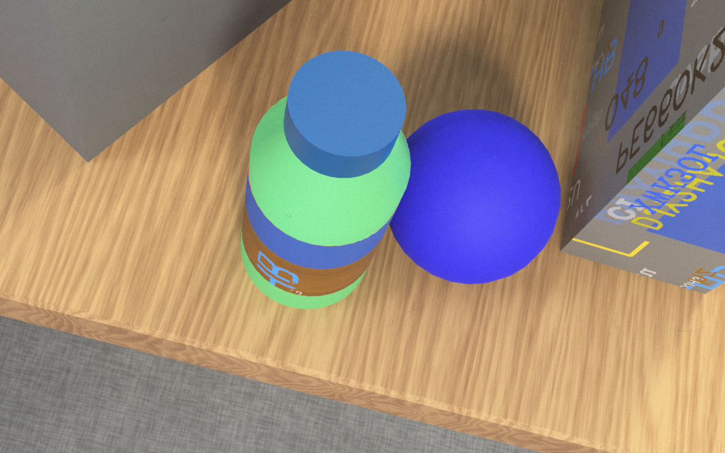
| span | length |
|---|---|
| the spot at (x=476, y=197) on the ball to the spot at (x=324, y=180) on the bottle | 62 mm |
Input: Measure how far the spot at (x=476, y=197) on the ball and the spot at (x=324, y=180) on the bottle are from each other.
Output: 62 mm
